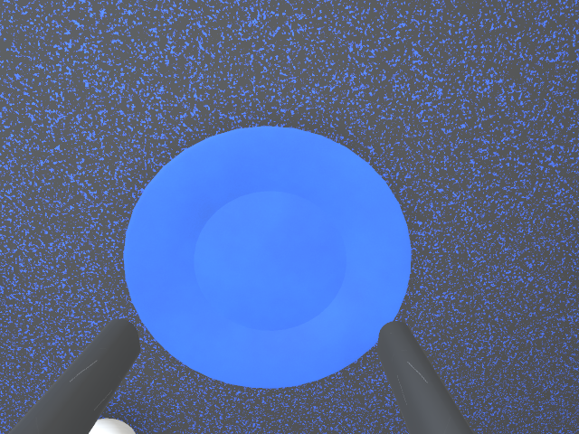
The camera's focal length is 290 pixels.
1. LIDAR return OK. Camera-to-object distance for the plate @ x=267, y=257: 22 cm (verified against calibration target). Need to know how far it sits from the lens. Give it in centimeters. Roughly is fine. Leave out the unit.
22
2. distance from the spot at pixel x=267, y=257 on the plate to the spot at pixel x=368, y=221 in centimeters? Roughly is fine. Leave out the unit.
8
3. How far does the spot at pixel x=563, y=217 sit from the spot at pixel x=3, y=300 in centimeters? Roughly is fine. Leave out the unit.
44
